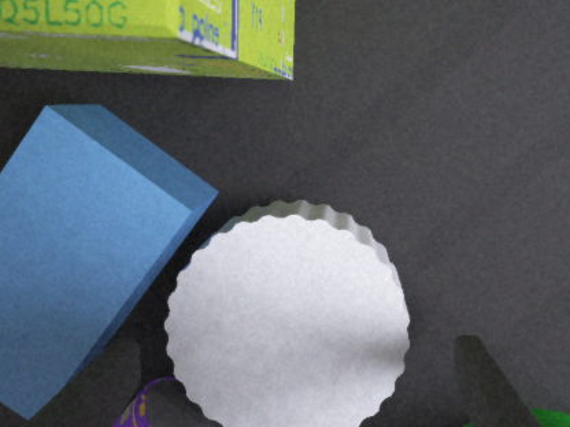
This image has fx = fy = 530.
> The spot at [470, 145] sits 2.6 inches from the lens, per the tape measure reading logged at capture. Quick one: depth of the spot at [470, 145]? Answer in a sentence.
I'll go with the given 2.6 inches.
